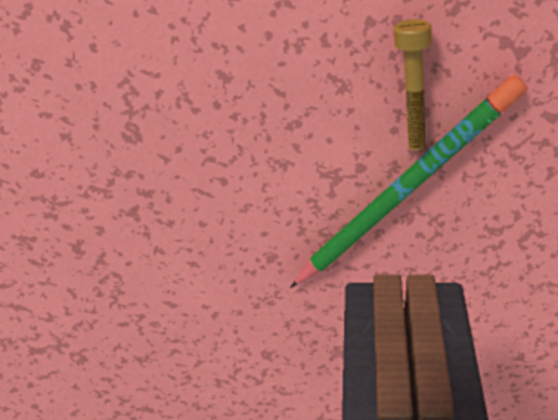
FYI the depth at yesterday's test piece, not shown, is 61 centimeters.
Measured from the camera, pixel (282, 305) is 24.6 centimeters away.
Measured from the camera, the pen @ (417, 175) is 19.3 centimeters away.
